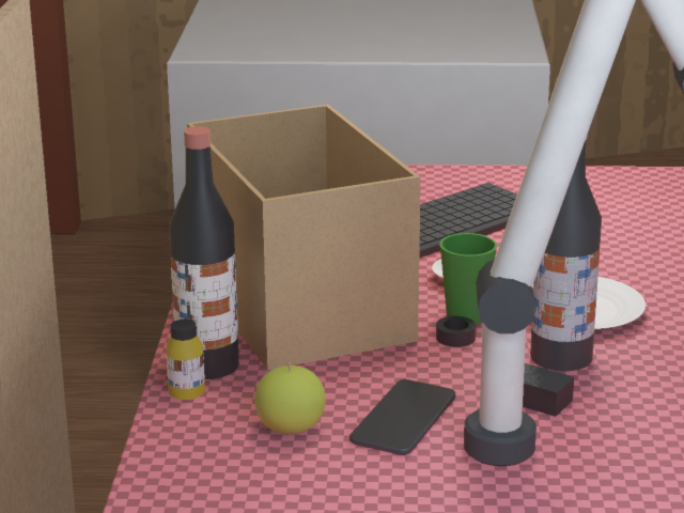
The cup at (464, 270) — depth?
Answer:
6.4ft
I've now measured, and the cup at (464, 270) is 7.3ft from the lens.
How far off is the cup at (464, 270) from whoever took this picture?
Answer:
7.3ft
